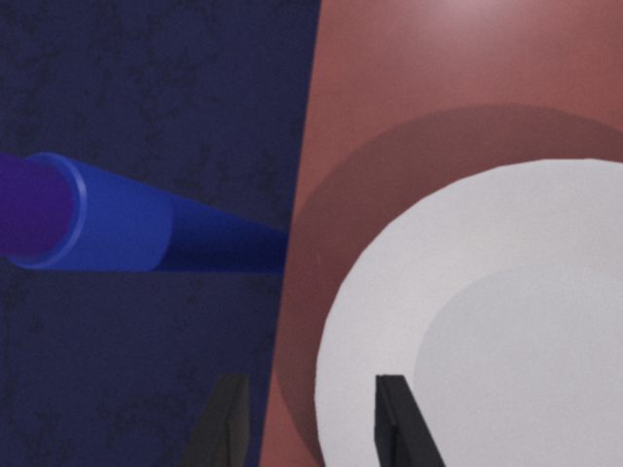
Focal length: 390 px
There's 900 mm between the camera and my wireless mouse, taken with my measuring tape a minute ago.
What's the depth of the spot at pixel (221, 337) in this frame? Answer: 1002 mm
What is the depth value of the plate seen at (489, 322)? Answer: 226 mm
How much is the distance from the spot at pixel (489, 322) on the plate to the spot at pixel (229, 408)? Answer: 171 mm
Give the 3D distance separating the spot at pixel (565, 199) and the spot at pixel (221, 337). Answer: 915 mm
